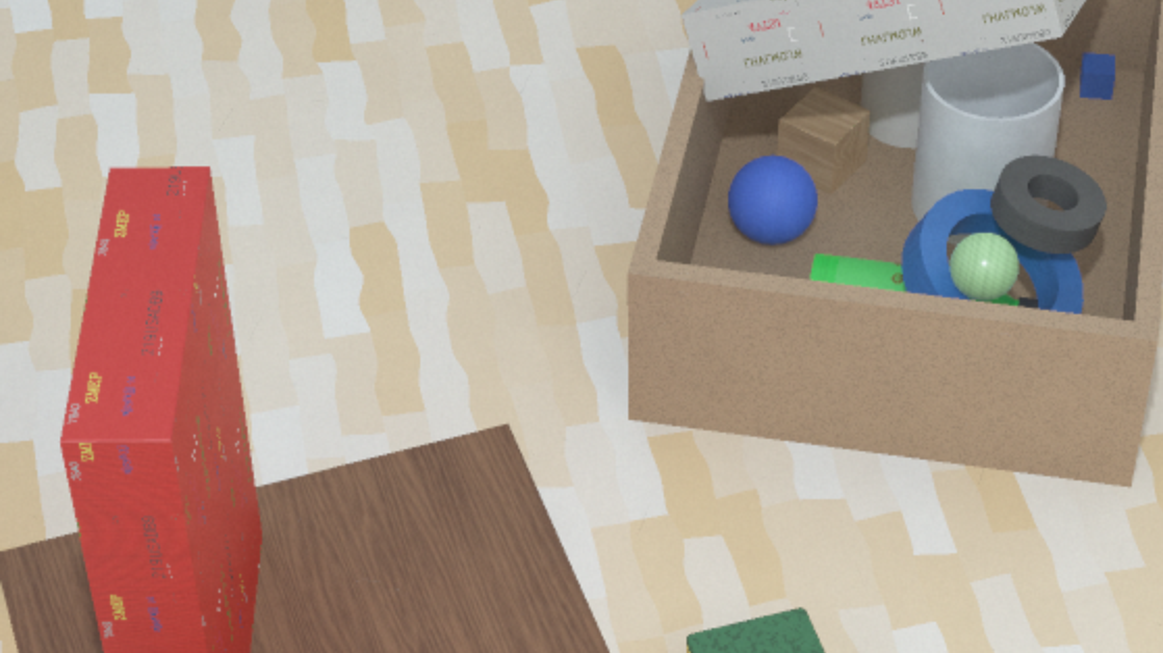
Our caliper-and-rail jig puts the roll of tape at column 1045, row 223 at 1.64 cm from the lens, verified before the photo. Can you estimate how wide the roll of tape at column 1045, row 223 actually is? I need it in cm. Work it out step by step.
1.64 cm can't be right, so I'll go by the picture.
Depth ~ 163.9 cm
Opposite edges: (999, 180), (1098, 229)
Size in the image = sqrt((1098 - 999)**2 + (229 - 180)**2) = 110 px
Focal length ~ 2770 px
Actual size = depth * size in the image / focal length = 163.9 * 110 / 2770 = 6.5 cm
